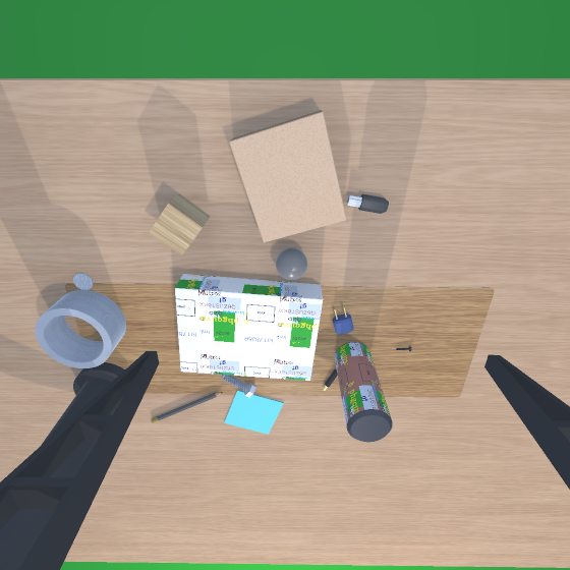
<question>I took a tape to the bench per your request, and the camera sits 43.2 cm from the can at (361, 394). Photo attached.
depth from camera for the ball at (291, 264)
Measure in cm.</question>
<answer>~42.7 cm.</answer>
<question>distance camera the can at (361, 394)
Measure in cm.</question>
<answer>43.2 cm.</answer>
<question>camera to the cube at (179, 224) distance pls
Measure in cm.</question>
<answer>~39.9 cm.</answer>
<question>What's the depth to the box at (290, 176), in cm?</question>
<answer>~38.3 cm.</answer>
